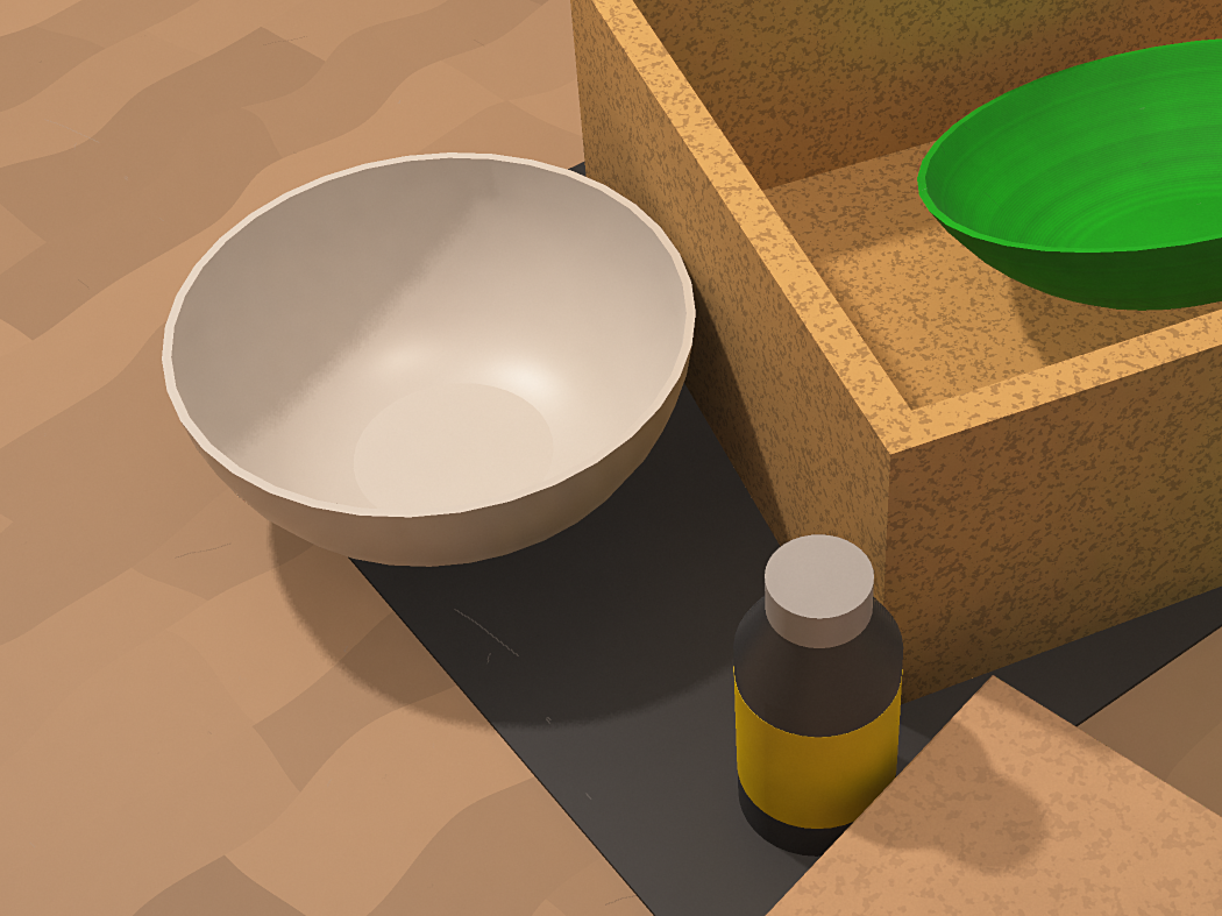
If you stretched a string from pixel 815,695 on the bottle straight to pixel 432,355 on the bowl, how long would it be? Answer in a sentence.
As the crow flies, pixel 815,695 on the bottle to pixel 432,355 on the bowl is 257 millimetres.
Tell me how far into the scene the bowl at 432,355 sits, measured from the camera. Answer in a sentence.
Measured from the camera, the bowl at 432,355 is 793 millimetres away.
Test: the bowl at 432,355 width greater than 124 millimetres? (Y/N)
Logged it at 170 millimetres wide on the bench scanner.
Y
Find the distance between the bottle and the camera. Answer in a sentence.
Seen from the camera, the bottle lies at a depth of 603 millimetres.
